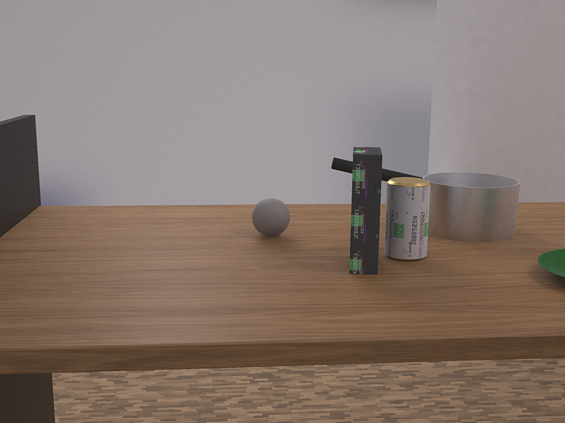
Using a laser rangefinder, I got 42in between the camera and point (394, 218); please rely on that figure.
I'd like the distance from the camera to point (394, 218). 42in
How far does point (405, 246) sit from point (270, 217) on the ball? 9.6in
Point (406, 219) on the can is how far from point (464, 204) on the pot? 6.9in
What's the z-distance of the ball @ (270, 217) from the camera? 46.7in
